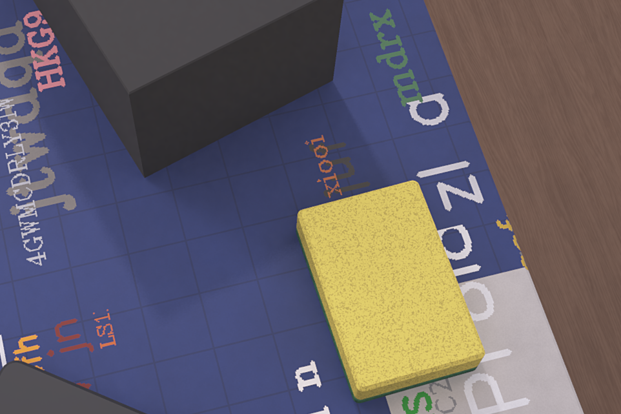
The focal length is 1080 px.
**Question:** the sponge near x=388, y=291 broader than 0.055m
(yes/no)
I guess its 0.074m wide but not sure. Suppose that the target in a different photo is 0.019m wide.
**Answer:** Yes

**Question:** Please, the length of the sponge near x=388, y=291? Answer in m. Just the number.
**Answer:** 0.11

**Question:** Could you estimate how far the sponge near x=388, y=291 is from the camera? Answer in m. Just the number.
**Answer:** 0.576

